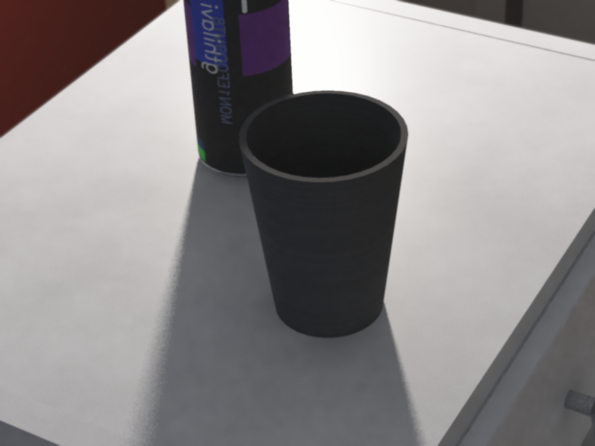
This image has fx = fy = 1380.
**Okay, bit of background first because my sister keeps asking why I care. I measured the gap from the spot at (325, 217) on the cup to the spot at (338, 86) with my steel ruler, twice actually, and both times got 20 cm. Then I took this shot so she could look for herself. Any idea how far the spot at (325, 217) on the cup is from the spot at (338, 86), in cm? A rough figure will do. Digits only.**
20

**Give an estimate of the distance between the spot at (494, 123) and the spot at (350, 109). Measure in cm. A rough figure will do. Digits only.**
14

